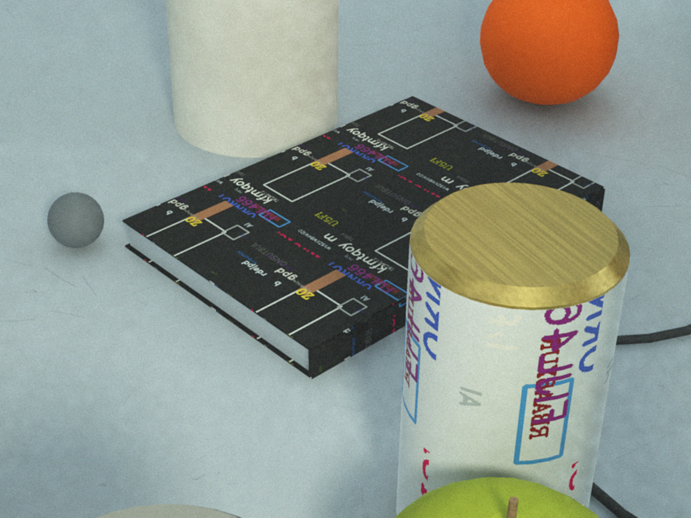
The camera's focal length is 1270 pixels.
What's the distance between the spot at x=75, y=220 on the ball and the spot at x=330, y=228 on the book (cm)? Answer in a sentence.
They're about 11.5 cm apart.
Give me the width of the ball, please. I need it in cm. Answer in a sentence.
It measures about 2.5 cm.
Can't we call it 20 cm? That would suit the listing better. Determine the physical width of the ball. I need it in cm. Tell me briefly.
2.5 cm, roughly.
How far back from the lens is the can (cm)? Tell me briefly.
Looks like 36.3 cm.
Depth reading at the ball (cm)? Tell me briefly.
Approximately 57.4 cm.
